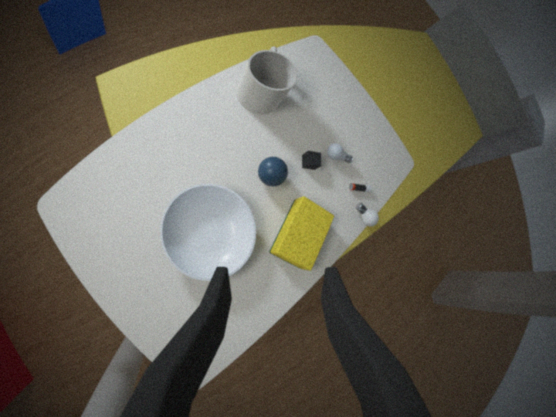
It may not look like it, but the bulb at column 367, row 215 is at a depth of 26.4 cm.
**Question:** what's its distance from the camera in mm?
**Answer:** 264 millimeters

